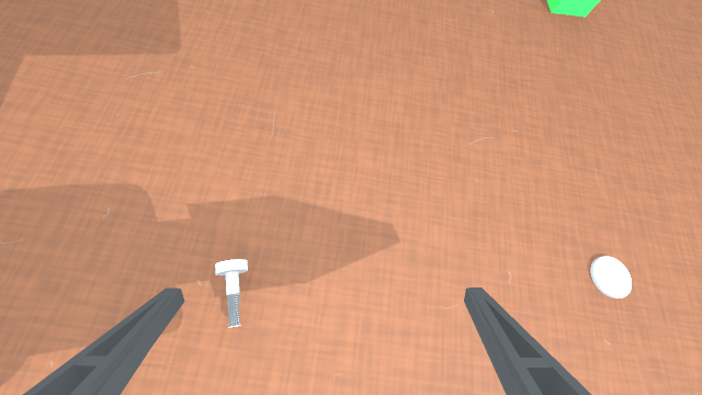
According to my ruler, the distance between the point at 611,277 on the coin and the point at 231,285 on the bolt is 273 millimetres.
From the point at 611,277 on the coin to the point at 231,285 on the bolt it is 273 millimetres.
